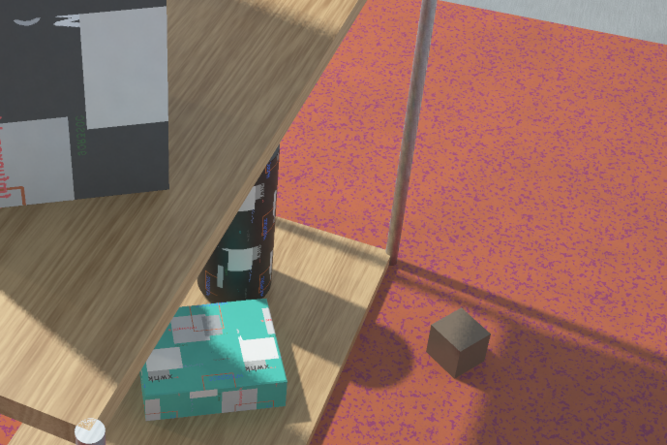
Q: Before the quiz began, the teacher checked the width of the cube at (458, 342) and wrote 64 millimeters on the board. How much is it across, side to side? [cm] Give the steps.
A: Physical span = 6.4 cm, as given
No estimate is needed, so the answer is 6.4 cm.
